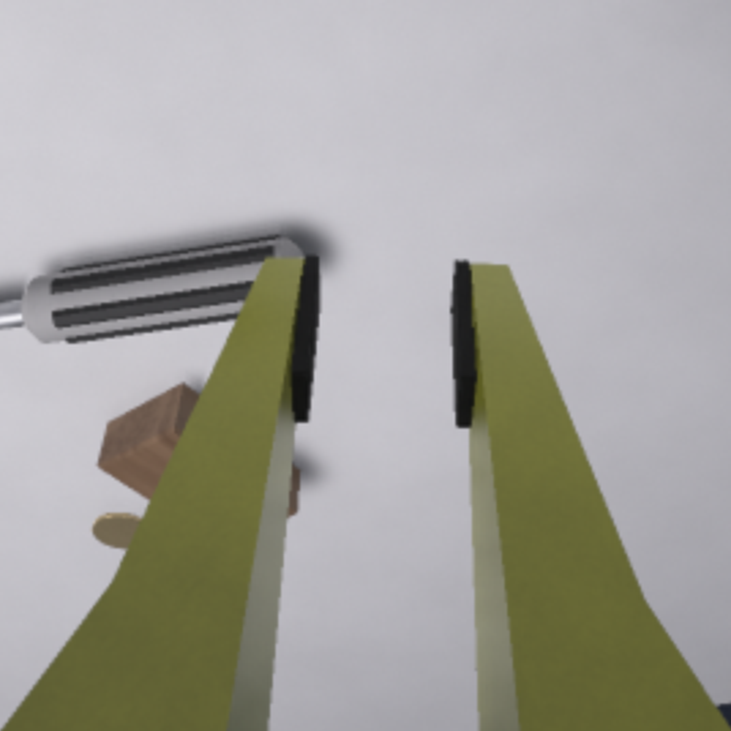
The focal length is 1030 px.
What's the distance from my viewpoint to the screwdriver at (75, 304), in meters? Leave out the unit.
0.266
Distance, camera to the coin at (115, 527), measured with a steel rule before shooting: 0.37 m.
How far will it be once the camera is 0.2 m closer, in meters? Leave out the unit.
0.17
